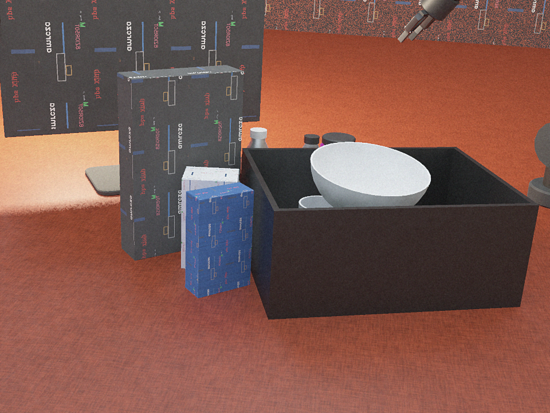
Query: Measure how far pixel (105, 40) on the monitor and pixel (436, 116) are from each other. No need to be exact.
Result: Approx. 47 inches
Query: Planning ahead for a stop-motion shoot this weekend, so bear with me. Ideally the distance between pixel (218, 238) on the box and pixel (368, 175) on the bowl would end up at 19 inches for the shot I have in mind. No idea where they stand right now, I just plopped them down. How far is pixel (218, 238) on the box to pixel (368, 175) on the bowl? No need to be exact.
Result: Approx. 12 inches
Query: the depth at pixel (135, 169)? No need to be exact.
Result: Approx. 47 inches
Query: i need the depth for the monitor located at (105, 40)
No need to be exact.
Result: Approx. 59 inches
